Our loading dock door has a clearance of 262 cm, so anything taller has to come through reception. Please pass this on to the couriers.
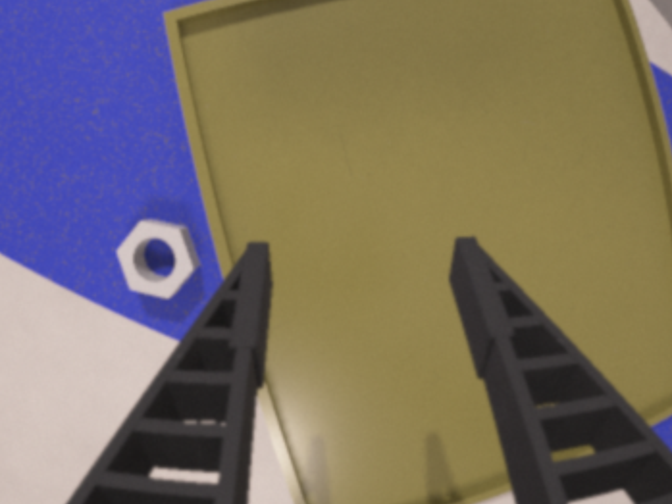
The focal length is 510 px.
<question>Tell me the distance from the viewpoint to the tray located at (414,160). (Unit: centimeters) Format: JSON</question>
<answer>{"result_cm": 24}</answer>
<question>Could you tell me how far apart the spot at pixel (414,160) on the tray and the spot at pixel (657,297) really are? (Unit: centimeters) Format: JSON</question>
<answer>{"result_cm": 17}</answer>
